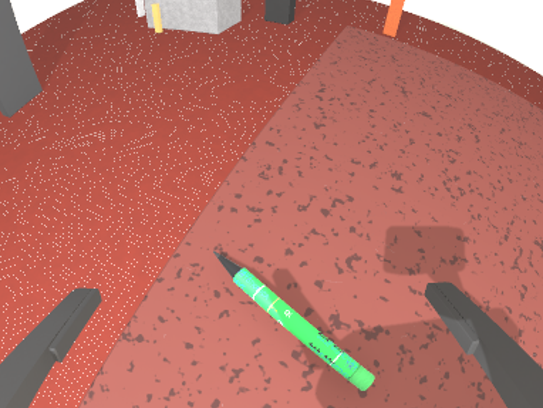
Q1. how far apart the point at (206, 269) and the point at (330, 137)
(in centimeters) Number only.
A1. 18.7

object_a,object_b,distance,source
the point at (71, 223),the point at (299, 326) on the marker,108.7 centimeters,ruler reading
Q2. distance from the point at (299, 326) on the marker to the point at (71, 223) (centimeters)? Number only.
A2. 108.7

